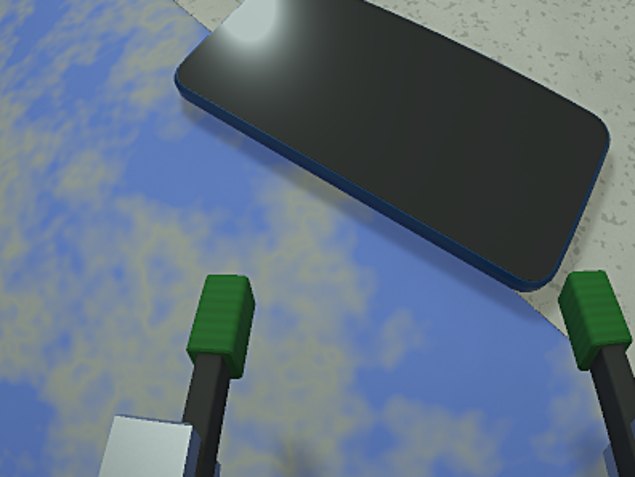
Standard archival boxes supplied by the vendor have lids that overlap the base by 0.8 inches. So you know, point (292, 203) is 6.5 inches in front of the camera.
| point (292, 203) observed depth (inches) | 6.5 |
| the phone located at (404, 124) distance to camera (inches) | 6.4 |
